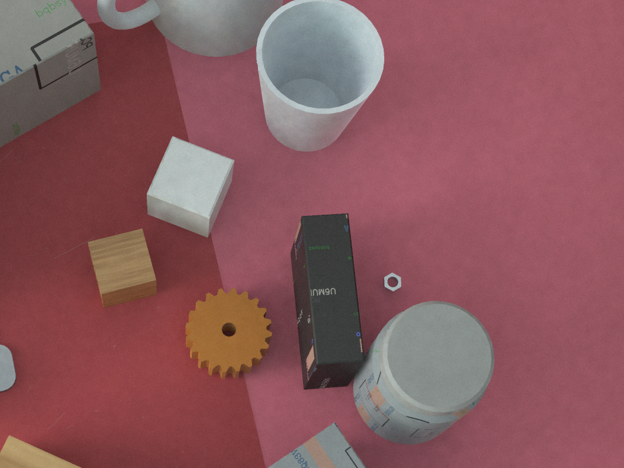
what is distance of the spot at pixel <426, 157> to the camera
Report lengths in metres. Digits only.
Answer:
0.764
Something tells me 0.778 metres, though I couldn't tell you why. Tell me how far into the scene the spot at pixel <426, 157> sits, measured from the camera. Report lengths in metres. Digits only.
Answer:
0.764
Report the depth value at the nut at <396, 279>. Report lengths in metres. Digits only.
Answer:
0.735
